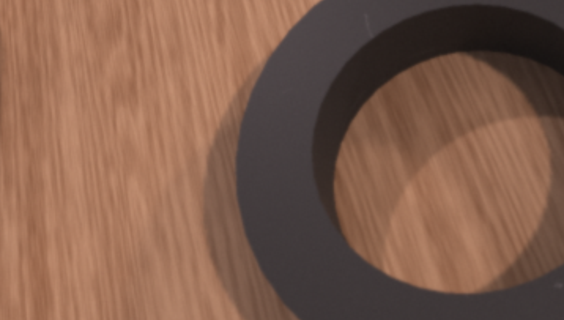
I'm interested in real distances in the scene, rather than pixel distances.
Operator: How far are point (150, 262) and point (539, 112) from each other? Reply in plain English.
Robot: It comes to 11cm.
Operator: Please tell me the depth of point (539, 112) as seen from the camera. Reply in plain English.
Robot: That's 21cm.
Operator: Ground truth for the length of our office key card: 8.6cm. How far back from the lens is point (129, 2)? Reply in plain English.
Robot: Maybe 27cm.
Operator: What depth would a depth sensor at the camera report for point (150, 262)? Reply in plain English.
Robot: About 23cm.
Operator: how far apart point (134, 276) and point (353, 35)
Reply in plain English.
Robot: About 9cm, straight-line.
